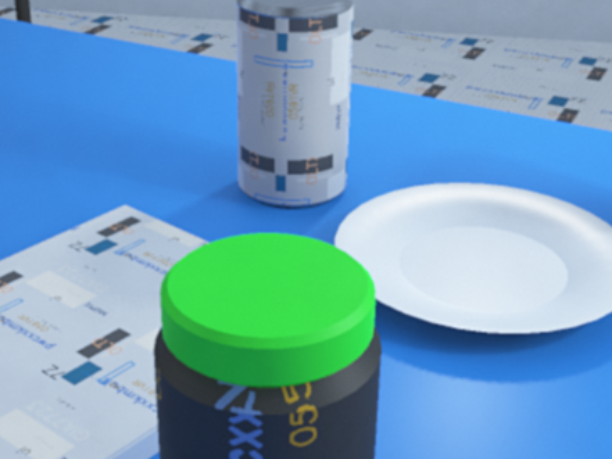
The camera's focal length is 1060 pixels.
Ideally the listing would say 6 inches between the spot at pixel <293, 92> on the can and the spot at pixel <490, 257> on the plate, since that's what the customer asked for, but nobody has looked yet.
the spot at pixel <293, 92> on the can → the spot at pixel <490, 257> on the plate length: 5.5 inches
